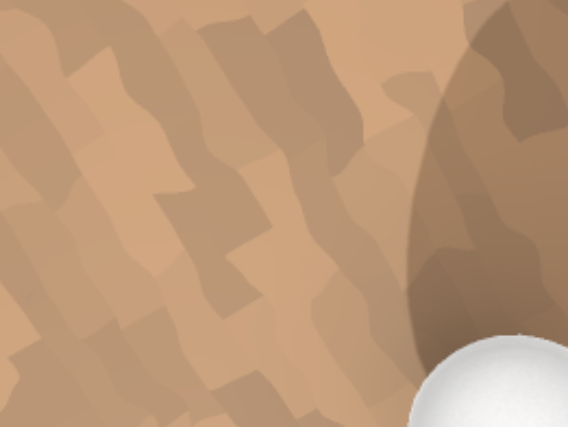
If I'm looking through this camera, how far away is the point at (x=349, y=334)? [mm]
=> around 201 mm
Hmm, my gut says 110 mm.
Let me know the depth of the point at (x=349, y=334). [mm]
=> around 201 mm
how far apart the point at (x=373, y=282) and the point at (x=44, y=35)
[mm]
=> around 85 mm
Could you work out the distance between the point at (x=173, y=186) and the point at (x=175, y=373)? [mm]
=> around 42 mm
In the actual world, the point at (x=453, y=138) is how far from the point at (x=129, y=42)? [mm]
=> around 69 mm
